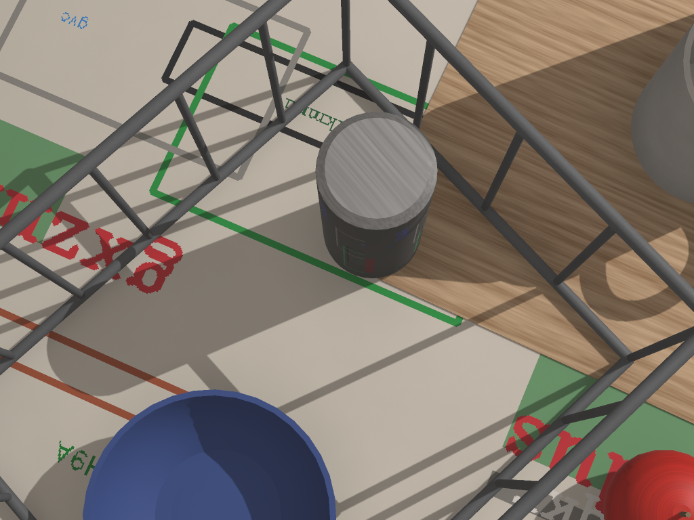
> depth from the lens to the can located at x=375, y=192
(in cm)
49.2cm.
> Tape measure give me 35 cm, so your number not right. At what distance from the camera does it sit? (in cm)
35cm.
